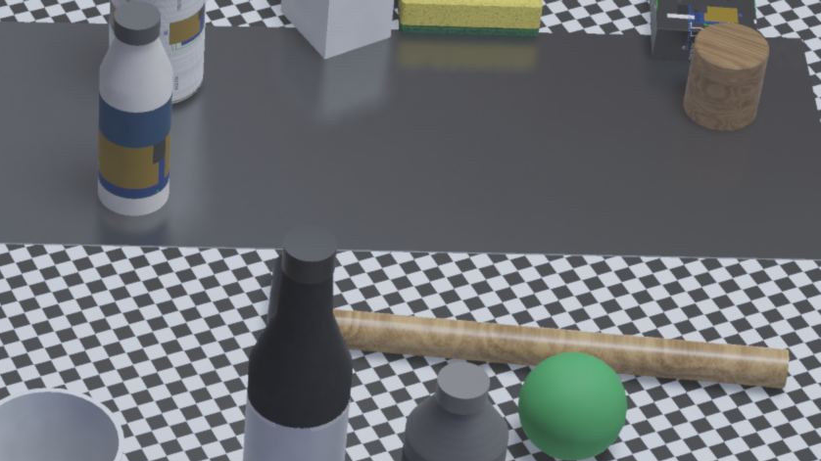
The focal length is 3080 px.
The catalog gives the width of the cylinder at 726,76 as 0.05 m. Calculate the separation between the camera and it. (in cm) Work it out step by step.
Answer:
Real size = 5.0 cm, as given
Edges: (690, 69), (762, 84)
Size in pixels = √((762 − 690)² + (84 − 69)²) = 74 px
Depth = focal length × real size / size in pixels = 3080 × 5.0 / 74 = 208.1 cm
